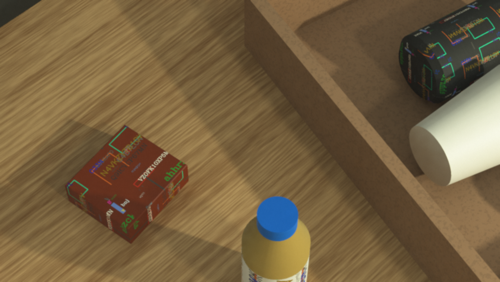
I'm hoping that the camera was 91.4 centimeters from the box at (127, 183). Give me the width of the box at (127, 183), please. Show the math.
Distance from the camera: about 90.5 cm
Edge pixels: (94, 218), (159, 147)
Apparent size = sqrt((159 - 94)^2 + (218 - 147)^2) = 96 px
Focal length: about 1050 px
Actual size = distance from the camera * apparent size / focal length = 90.5 * 96 / 1050 = 8.3 cm
